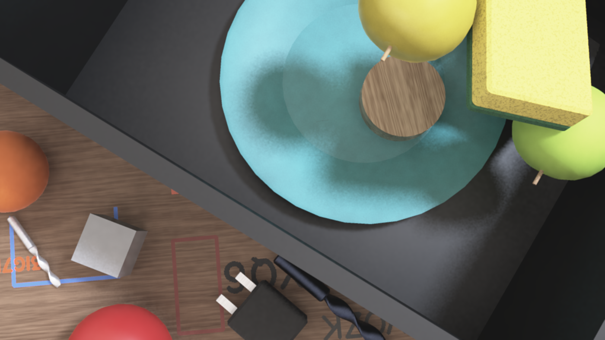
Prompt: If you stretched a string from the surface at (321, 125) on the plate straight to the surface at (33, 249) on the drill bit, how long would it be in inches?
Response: 9.6 inches

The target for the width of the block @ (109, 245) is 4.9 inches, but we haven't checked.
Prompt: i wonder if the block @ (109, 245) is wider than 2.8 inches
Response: no

